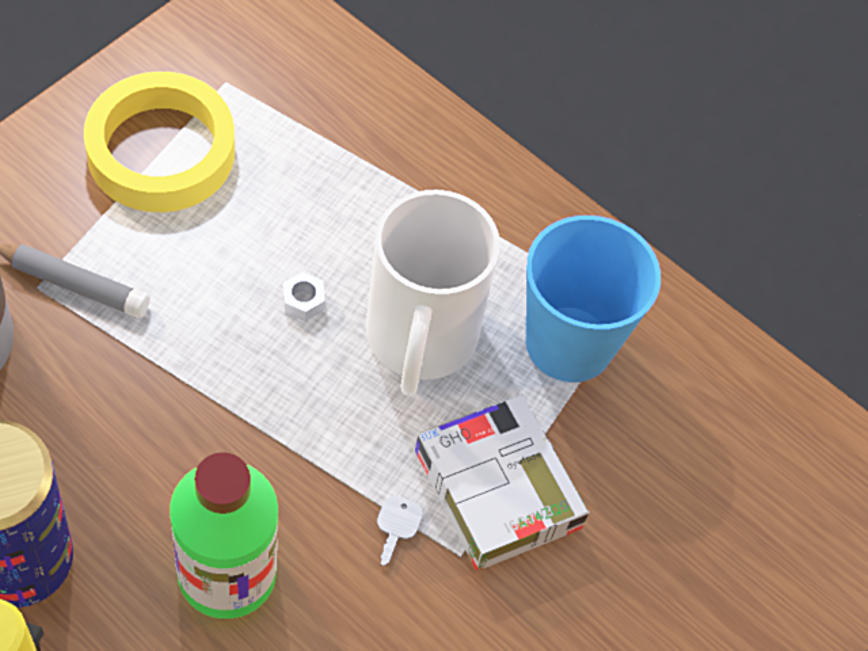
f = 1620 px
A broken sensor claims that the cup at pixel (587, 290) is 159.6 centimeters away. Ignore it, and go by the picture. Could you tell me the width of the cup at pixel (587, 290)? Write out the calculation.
Distance ≈ 97.5 cm
Opposite edges: (526, 299), (654, 299)
Span in the image = 654 - 526 = 128 px
Real span = distance × span in the image / focal length = 97.5 × 128 / 1620 = 7.7 cm
